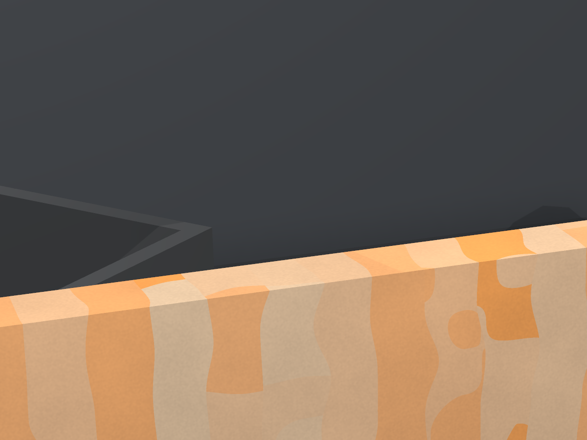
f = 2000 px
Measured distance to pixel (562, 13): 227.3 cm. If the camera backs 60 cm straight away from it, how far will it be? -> 287.3 cm.
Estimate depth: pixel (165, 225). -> Approx. 148.5 cm.
